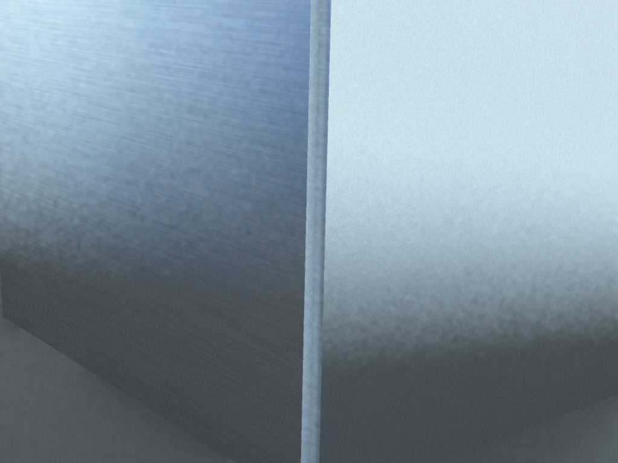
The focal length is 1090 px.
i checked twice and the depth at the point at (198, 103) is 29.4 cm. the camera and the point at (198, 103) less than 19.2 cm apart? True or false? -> false
